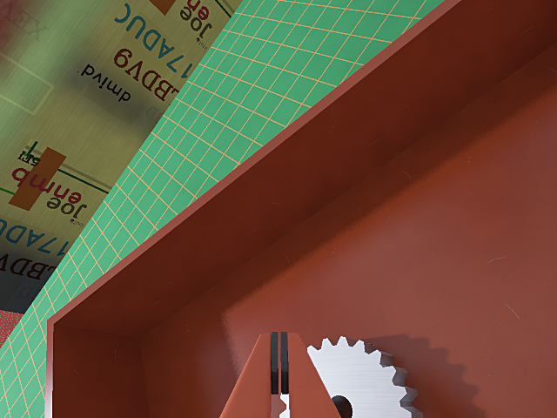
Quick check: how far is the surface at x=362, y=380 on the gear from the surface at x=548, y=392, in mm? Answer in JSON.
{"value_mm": 61}
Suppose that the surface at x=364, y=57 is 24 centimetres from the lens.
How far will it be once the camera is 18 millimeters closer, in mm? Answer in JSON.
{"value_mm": 222}
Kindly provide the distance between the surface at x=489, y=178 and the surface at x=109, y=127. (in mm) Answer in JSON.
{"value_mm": 473}
